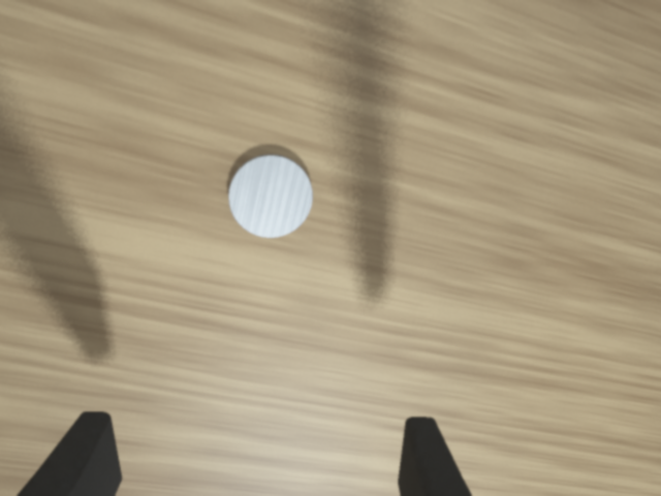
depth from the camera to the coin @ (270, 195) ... 115 mm.
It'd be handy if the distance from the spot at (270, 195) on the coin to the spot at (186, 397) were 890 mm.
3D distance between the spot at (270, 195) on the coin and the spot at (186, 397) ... 60 mm.
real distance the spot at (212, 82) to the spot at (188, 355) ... 69 mm.
